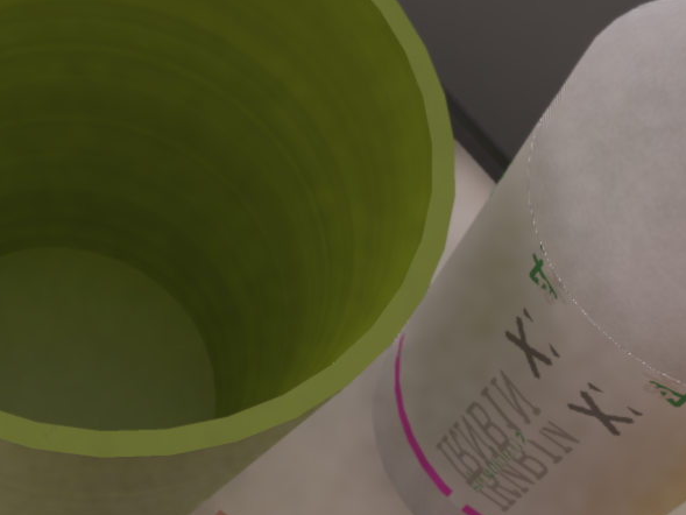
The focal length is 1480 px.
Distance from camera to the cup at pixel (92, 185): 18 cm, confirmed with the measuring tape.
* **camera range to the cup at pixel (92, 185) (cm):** 18
